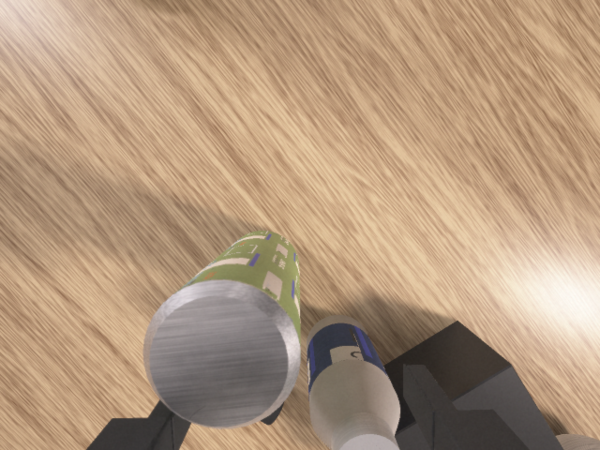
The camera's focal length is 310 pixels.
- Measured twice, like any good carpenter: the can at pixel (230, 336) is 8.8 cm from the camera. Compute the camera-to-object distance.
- 8.8 cm
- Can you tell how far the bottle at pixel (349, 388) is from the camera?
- 13.8 cm
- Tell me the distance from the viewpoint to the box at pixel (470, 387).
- 15.9 cm
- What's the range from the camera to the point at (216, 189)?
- 20 cm
